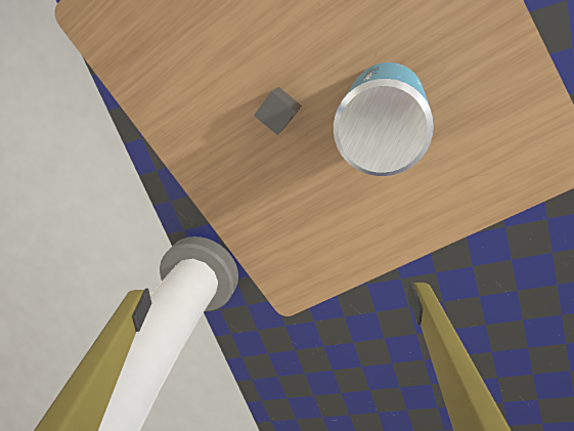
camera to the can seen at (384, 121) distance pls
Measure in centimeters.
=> 28.4 centimeters.
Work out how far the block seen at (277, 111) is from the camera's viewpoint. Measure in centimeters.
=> 39.3 centimeters.
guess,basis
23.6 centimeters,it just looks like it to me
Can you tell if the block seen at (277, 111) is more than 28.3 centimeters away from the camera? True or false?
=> True.
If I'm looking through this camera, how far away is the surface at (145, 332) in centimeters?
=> 37.5 centimeters.
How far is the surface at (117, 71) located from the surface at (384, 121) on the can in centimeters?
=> 29.6 centimeters.
